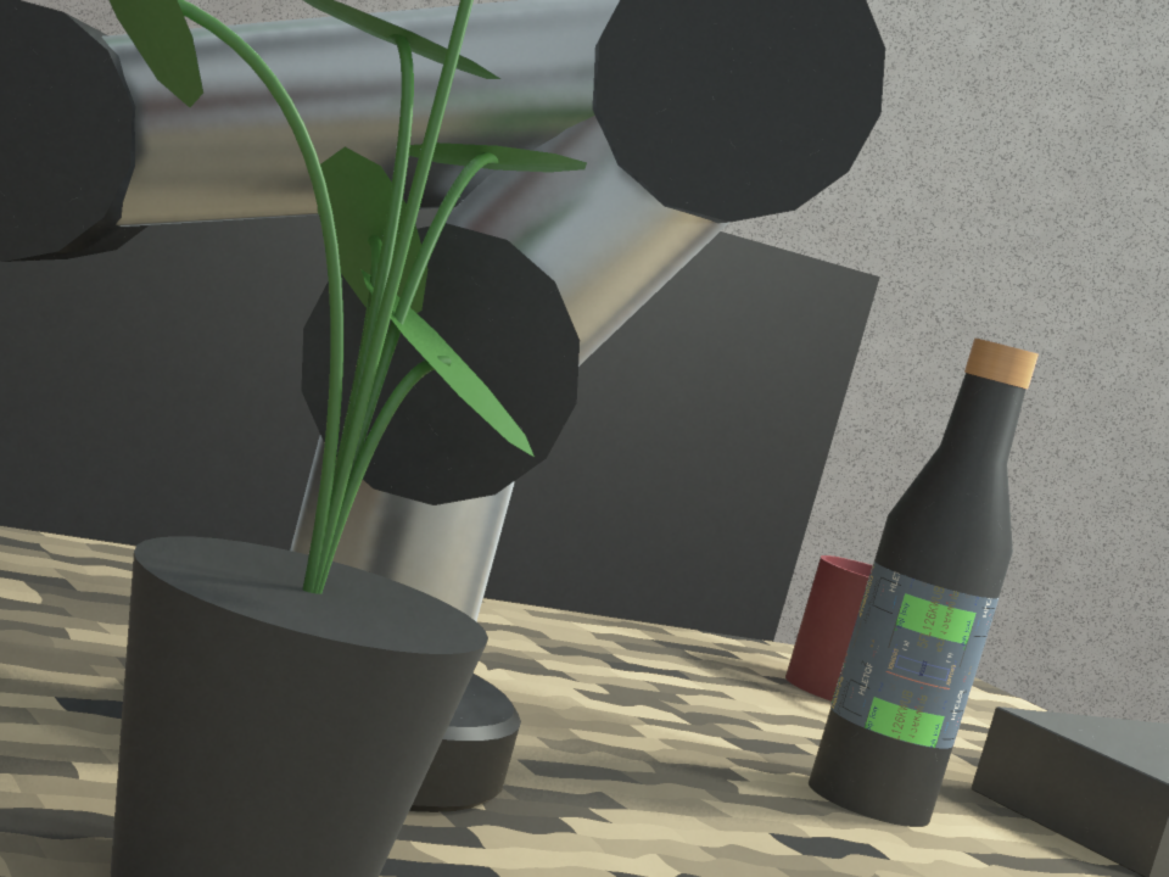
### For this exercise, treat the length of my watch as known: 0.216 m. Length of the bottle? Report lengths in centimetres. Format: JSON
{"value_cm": 23.1}

